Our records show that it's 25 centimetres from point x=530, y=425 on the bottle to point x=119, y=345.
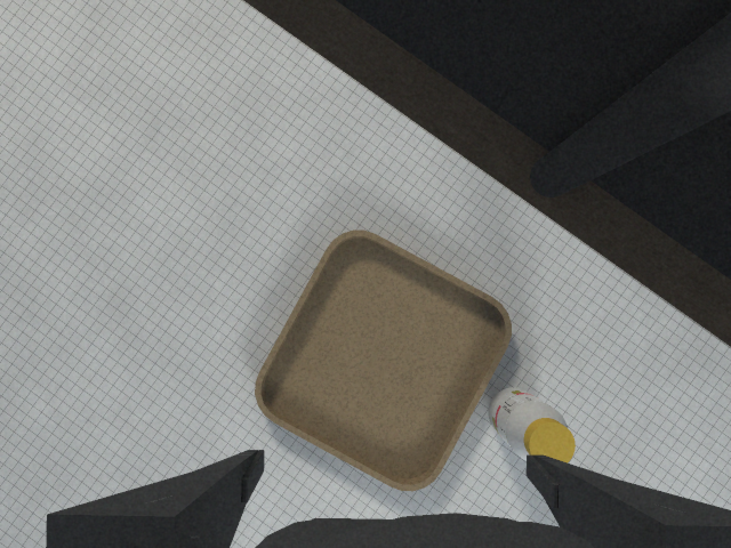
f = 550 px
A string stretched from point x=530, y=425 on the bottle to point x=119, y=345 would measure 25 centimetres.
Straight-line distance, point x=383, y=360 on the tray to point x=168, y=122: 20.3 centimetres.
